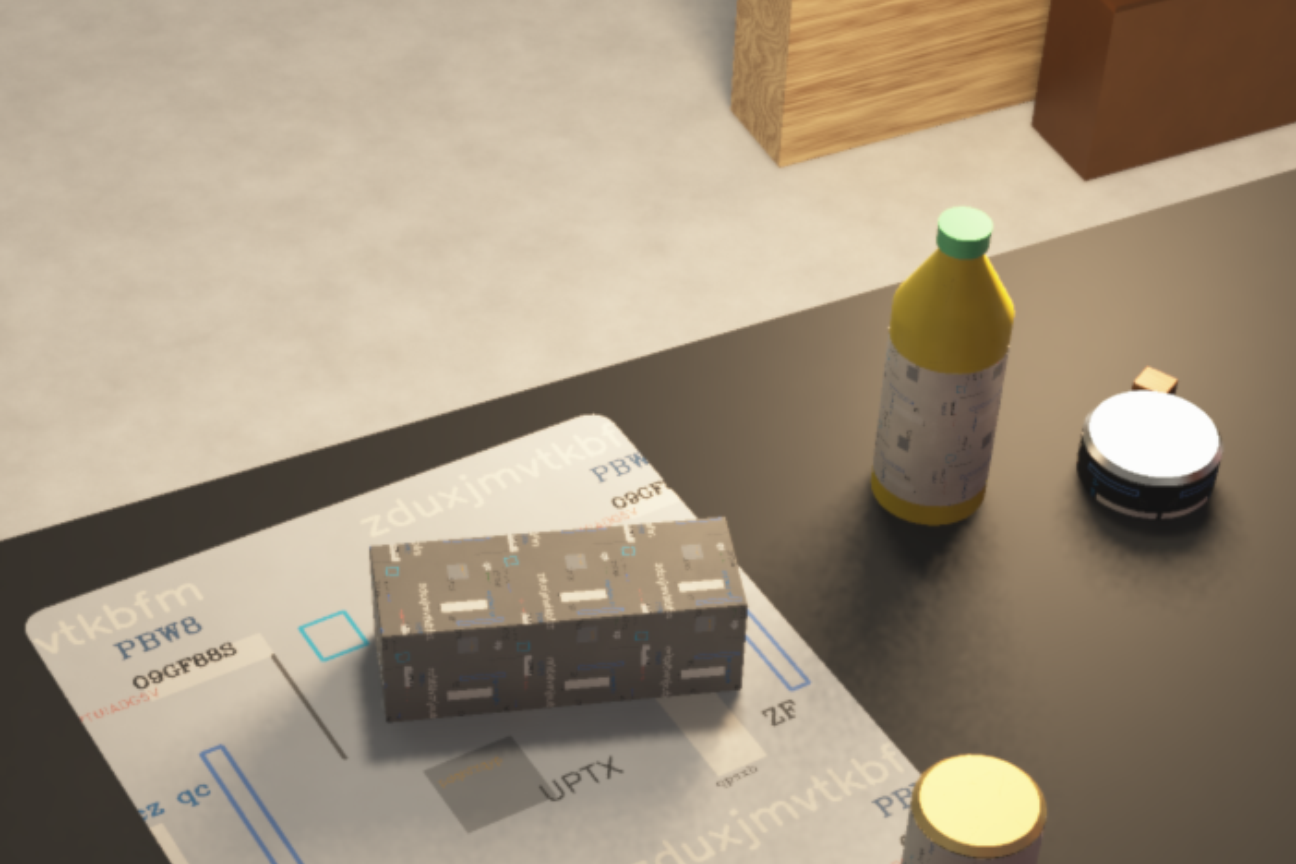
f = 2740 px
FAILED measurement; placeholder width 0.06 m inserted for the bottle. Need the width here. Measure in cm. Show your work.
Depth ≈ 155.7 cm
Opposite edges: (886, 357), (1003, 374)
Size in pixels = √((1003 - 886)² + (374 - 357)²) = 118 px
Real size = depth · size in pixels / focal length = 155.7 · 118 / 2740 = 6.7 cm
